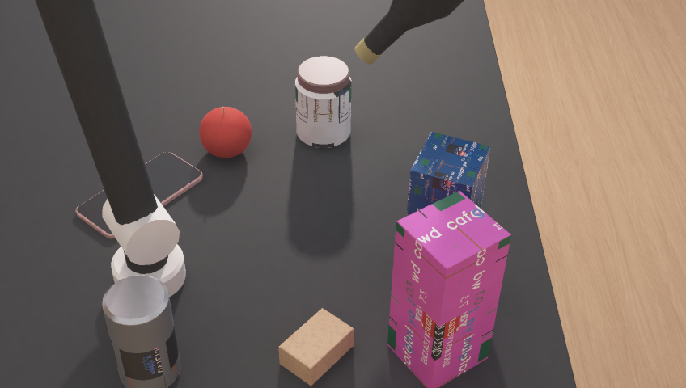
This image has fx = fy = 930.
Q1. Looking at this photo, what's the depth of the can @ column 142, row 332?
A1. 916 millimeters.

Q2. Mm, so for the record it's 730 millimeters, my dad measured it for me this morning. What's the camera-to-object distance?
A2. 730 millimeters.

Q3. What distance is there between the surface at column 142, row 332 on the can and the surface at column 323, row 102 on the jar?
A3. 355 millimeters.

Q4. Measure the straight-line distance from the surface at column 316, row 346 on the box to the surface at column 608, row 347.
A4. 1026 millimeters.

